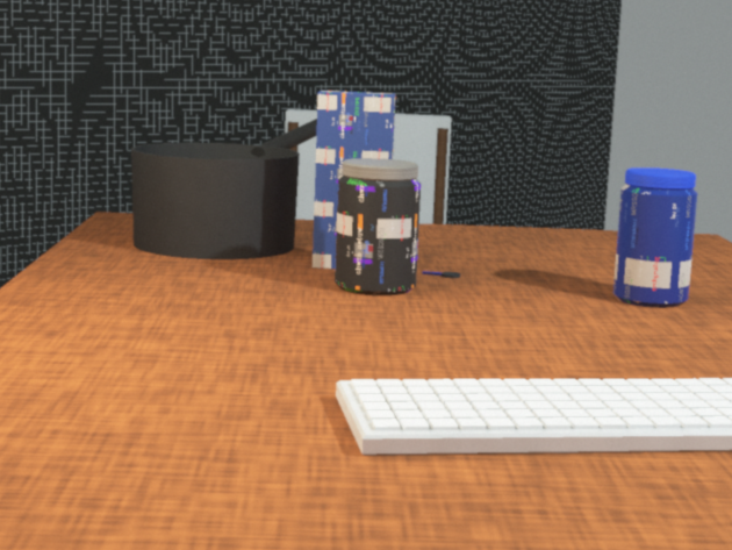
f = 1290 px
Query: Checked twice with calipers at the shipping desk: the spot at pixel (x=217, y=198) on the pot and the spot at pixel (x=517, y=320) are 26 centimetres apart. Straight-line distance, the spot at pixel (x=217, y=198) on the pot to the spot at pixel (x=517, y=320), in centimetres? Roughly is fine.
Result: 26 centimetres
